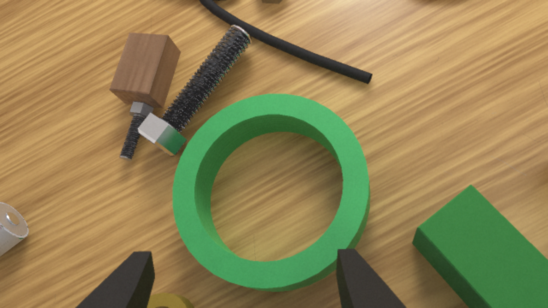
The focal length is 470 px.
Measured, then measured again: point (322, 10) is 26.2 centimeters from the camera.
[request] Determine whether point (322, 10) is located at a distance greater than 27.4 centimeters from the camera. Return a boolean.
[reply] False
